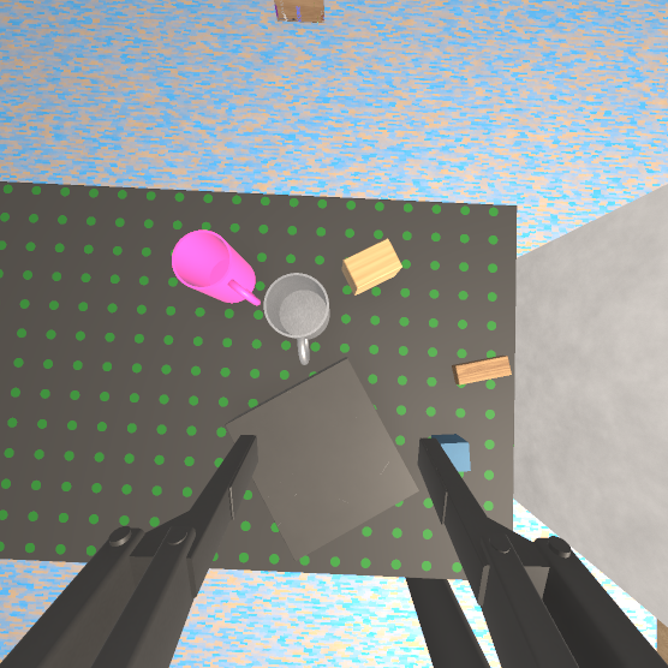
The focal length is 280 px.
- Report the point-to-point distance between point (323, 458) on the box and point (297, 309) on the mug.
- 0.221 m.
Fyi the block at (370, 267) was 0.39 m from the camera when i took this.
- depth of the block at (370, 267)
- 0.39 m.
